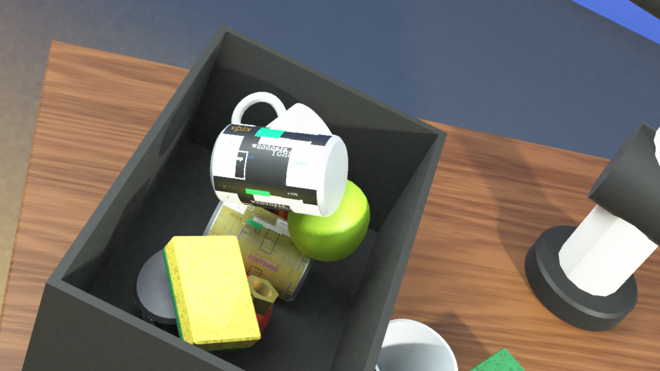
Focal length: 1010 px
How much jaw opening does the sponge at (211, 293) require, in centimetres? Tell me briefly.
About 6.9 cm across.
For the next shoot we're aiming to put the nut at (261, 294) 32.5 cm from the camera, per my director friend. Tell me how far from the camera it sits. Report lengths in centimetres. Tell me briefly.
The camera is 94.4 cm from the nut at (261, 294).
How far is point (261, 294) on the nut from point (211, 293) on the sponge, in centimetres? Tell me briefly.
About 8.2 cm.
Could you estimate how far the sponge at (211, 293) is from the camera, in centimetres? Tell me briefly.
Depth: 87.5 cm.
